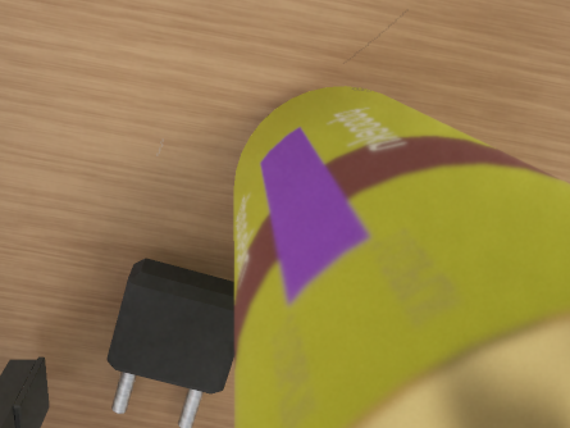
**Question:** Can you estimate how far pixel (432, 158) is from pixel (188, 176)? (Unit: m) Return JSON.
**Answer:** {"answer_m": 0.099}

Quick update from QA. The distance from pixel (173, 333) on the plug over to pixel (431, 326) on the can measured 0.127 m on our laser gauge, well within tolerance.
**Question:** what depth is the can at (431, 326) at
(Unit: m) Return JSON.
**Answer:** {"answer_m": 0.042}

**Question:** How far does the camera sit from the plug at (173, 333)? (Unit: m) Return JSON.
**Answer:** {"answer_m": 0.161}

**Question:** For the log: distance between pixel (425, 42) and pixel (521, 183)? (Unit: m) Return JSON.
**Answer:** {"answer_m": 0.105}

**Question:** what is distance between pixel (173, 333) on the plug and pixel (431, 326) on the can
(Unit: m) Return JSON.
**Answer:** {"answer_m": 0.127}

